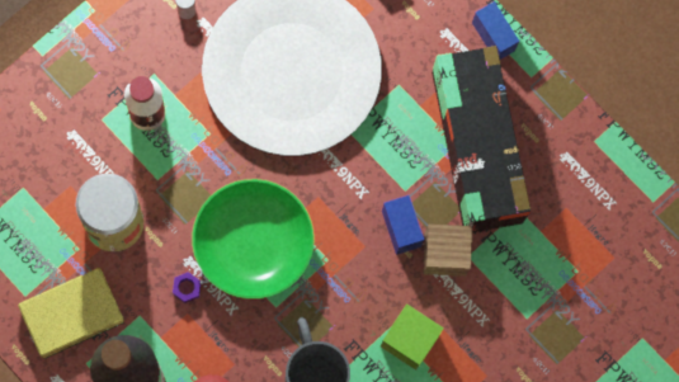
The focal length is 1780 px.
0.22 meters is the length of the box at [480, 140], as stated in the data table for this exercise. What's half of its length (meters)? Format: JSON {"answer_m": 0.11}
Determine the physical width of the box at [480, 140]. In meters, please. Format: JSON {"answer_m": 0.08}
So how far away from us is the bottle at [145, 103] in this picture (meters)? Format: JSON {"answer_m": 2.15}
